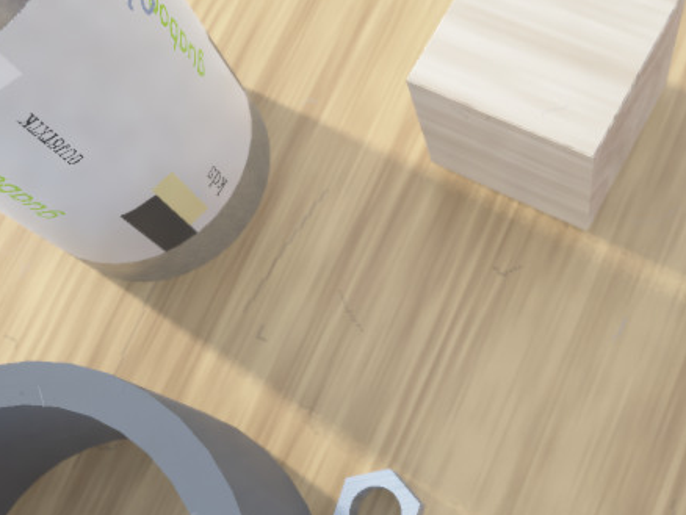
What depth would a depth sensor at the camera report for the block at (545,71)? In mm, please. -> 167mm
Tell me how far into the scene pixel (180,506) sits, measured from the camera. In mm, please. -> 197mm
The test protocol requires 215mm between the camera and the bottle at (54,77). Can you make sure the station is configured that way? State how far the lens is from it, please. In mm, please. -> 140mm
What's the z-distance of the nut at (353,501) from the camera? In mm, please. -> 182mm
